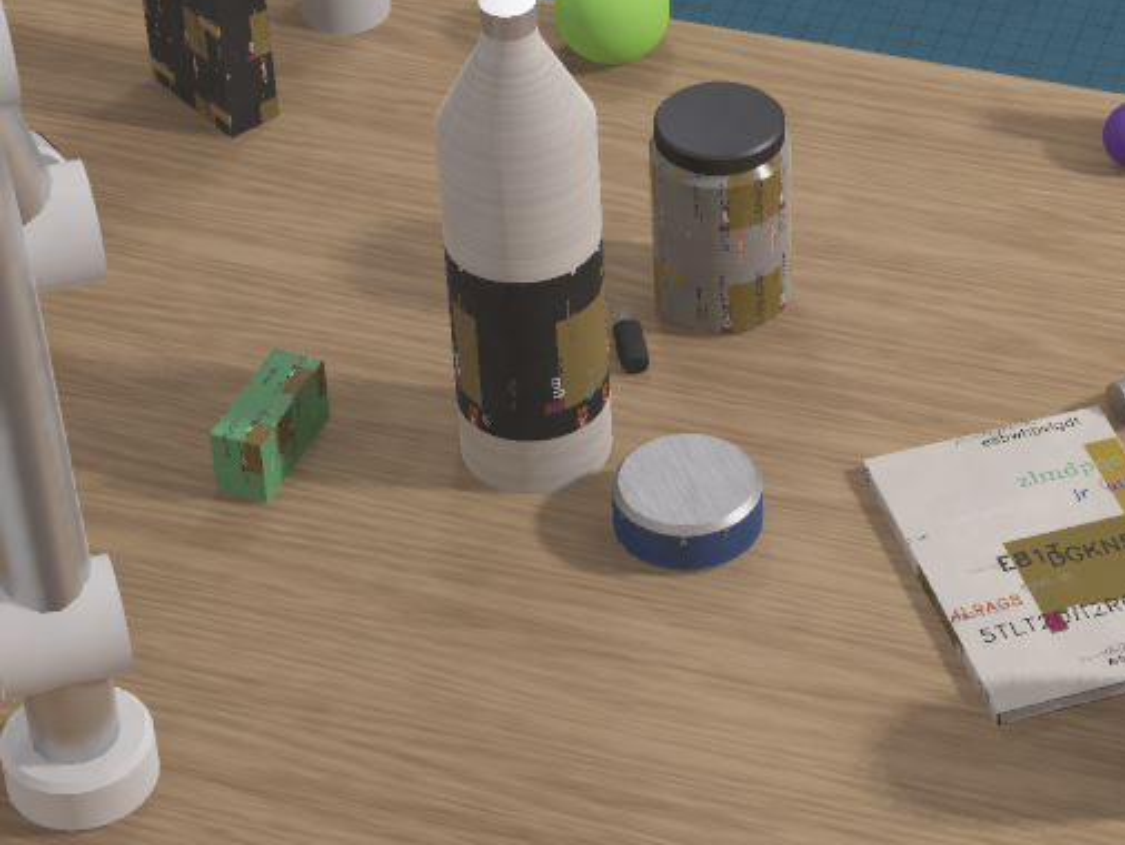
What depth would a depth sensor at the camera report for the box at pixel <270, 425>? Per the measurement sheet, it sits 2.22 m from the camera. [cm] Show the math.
Distance = 222.0 cm (from the question)
No estimate is needed, so the answer is 222.0 cm.
